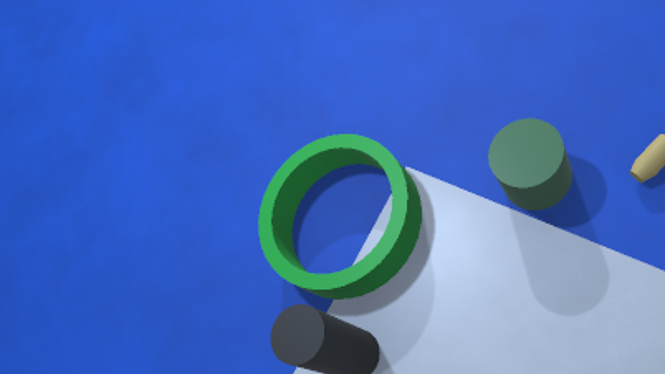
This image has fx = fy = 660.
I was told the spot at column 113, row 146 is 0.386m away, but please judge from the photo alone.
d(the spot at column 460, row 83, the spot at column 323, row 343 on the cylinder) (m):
0.185
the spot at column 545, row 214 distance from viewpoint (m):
0.342
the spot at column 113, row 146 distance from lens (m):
0.511
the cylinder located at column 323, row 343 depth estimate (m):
0.298
